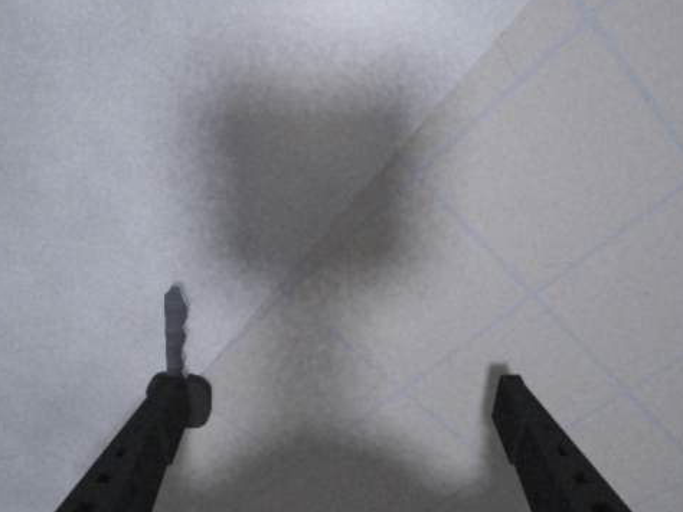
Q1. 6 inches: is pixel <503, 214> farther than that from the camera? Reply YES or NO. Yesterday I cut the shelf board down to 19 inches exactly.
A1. NO.

